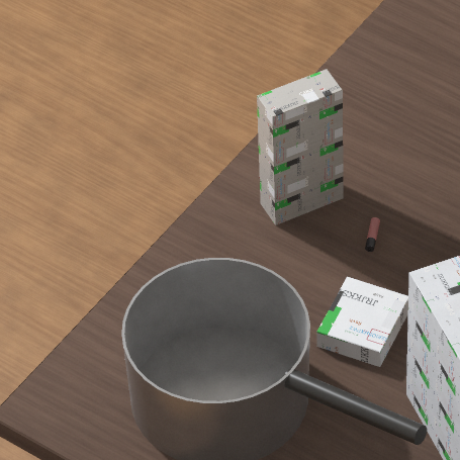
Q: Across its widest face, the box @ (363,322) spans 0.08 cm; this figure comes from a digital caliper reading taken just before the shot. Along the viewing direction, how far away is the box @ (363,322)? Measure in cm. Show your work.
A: 0.08 cm can't be right, so I'll go by the picture.
True span ≈ 8.1 cm
Endpoints: (328, 309), (397, 332)
Span in pixels = √((397 − 328)² + (332 − 309)²) = 73 px
Focal length ≈ 3020 px
Depth = focal length × true span / span in pixels = 3020 × 8.1 / 73 = 335.1 cm
